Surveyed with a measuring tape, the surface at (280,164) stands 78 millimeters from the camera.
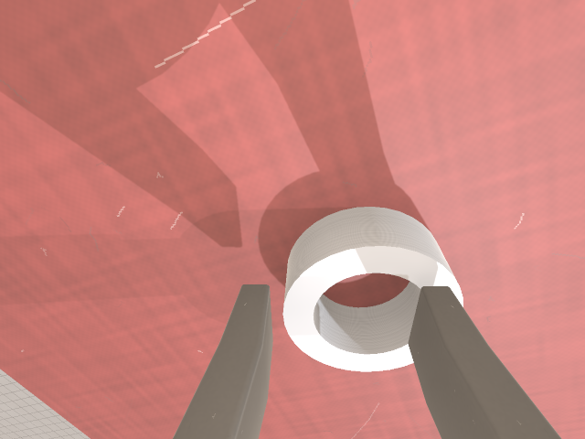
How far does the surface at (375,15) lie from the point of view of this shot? 62 millimeters
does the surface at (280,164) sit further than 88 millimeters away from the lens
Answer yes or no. no
